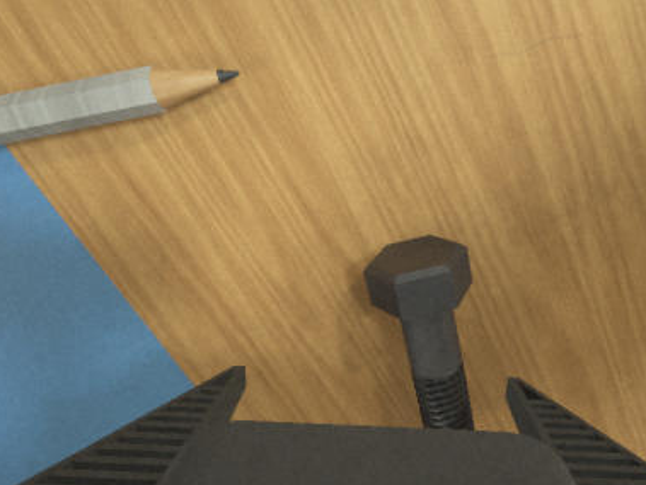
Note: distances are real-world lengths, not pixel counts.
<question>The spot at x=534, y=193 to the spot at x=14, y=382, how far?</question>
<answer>~0.167 metres</answer>
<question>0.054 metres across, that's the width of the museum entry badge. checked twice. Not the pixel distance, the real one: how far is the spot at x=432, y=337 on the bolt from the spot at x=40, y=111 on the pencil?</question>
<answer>~0.11 metres</answer>
